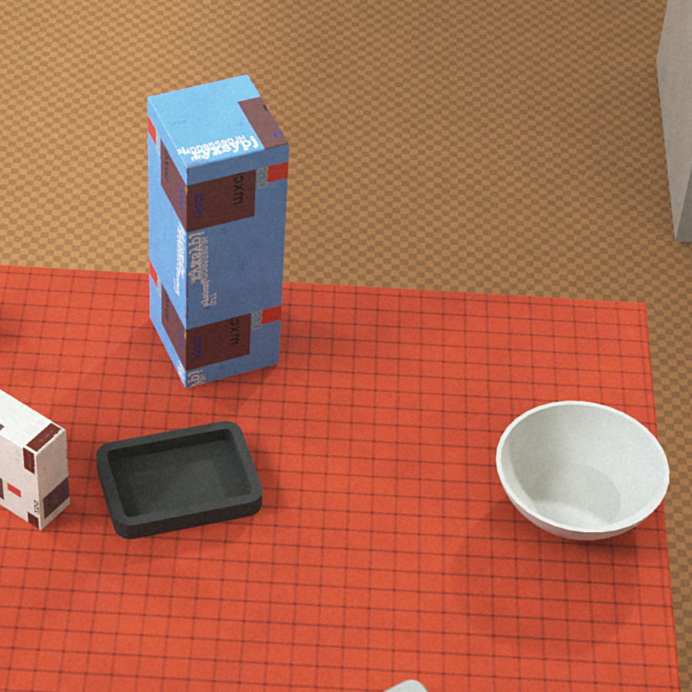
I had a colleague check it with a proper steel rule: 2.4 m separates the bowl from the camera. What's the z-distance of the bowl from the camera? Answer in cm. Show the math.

Depth = 240.0 cm (given)
There's nothing to calculate: the depth is 240.0 cm.
